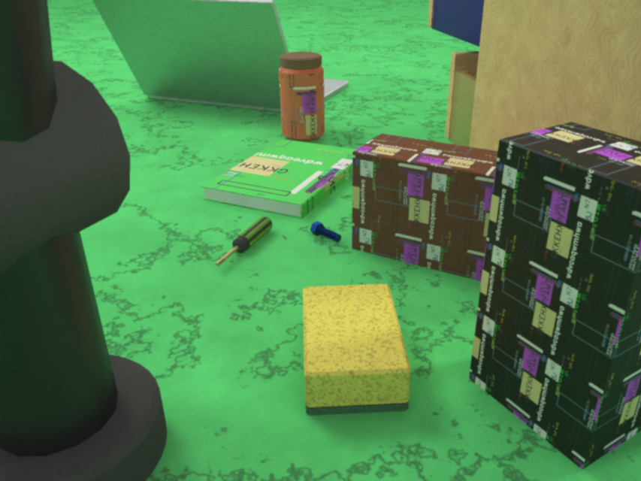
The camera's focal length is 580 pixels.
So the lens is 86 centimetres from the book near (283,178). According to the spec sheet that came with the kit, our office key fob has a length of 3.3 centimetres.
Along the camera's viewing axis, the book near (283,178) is 86 centimetres out.
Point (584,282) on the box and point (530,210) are 5.9 centimetres apart.
